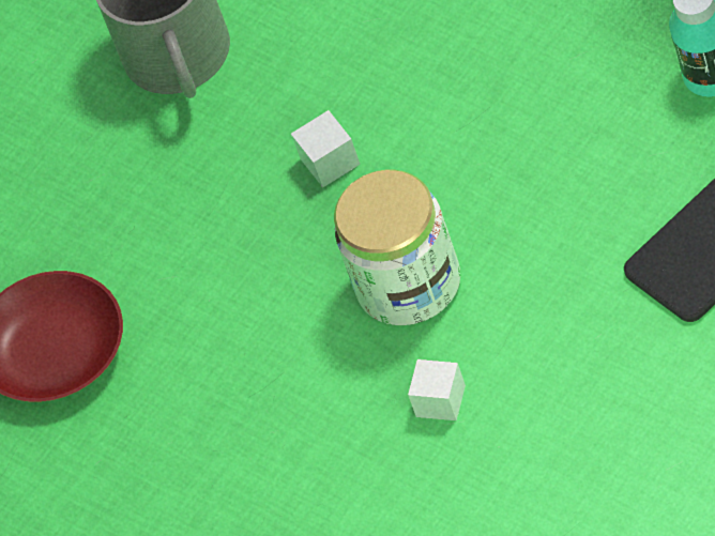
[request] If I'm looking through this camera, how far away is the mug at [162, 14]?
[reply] 4.28 meters
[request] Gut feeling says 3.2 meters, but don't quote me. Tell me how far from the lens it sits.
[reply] 4.28 meters
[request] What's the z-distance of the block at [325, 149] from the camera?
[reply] 4.13 meters
